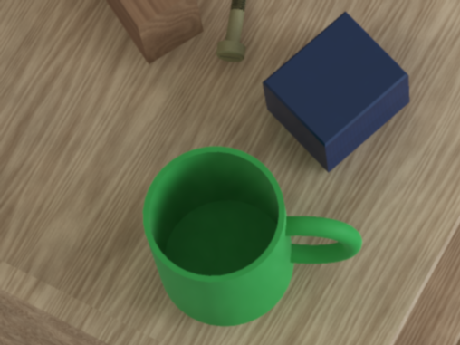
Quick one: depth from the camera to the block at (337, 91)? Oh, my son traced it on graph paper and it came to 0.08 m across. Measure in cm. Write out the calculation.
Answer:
Physical size ≈ 8.0 cm (your figure)
Edges: (290, 132), (383, 50)
Apparent size = √((383 - 290)² + (132 - 50)²) = 124 px
Focal length ≈ 2820 px
Depth = focal length · physical size / apparent size = 2820 · 8.0 / 124 = 181.9 cm
